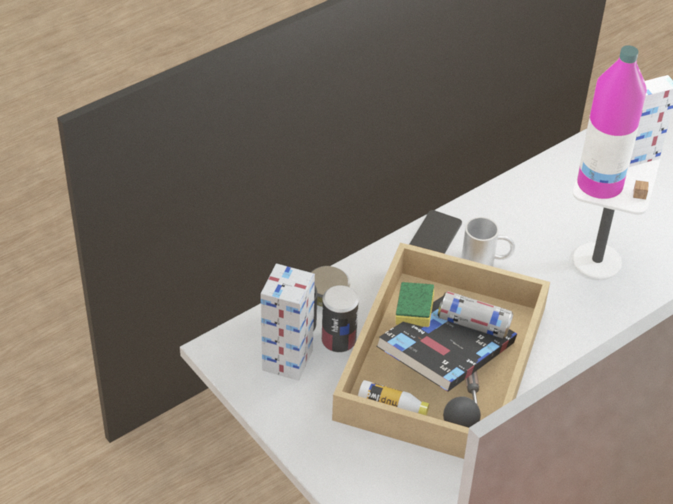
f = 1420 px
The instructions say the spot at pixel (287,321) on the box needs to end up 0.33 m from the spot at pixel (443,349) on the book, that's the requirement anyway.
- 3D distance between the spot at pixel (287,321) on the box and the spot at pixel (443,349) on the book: 0.3 m
